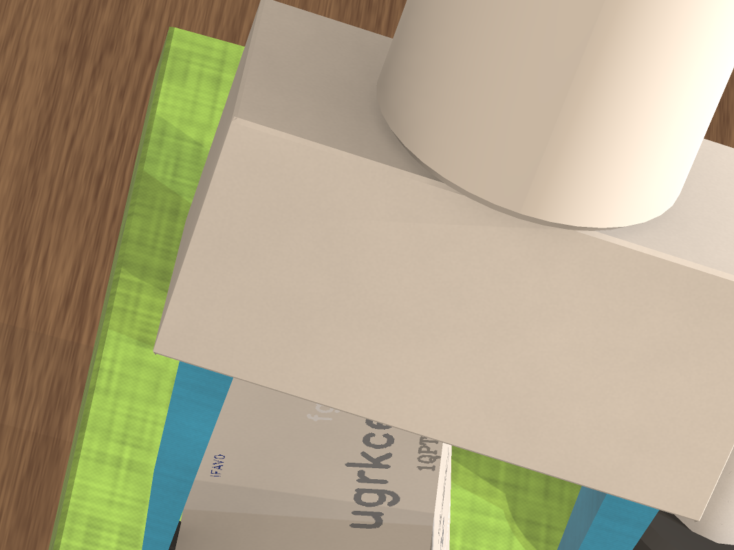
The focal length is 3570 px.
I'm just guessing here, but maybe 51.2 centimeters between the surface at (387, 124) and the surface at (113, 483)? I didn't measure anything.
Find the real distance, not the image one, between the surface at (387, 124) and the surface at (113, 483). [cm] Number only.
49.3

